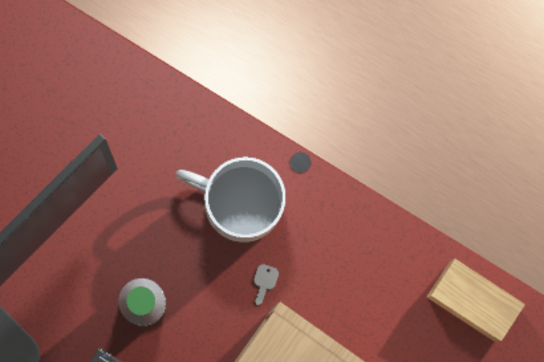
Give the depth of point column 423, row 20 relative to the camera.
12.1 ft
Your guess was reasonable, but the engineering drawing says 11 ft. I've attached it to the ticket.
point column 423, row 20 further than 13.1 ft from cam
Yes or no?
No
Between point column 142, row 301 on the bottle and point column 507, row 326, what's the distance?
1.2 ft
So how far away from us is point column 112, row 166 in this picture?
8.4 ft
